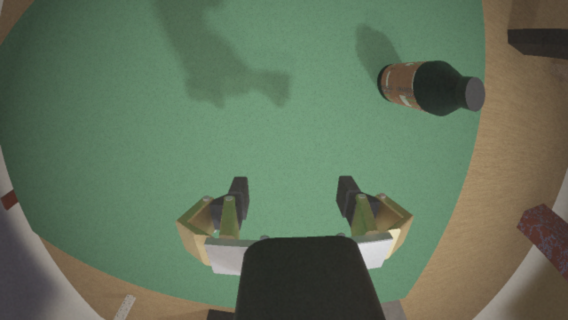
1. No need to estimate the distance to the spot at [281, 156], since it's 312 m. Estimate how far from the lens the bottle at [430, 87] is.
154 millimetres
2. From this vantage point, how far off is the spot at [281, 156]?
I think there's been a mix-up: it looks like 312 millimetres, not 312 m.
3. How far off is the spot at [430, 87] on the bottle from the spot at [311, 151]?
190 millimetres
